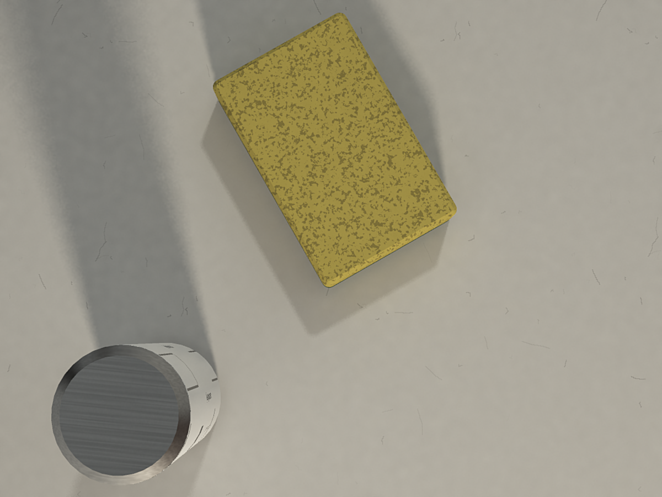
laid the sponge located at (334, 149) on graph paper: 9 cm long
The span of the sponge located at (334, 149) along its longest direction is 9 cm.
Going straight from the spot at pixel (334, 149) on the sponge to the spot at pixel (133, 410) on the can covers 14 cm.
